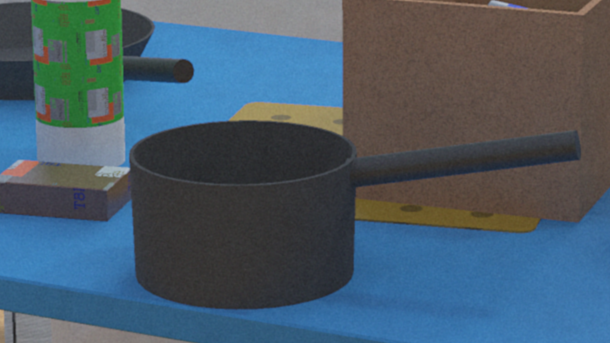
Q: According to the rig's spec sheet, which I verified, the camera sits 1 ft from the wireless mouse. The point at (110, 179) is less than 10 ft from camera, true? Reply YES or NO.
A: YES
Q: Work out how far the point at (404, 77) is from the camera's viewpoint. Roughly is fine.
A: About 7 ft
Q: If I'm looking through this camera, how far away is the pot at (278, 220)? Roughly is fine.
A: About 6 ft
